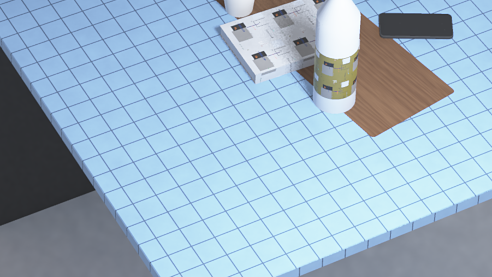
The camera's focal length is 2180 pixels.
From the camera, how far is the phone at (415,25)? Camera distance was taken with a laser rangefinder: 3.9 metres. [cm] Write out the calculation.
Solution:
Depth = 390.0 cm (your figure)
There's nothing to calculate: the depth is 390.0 cm.
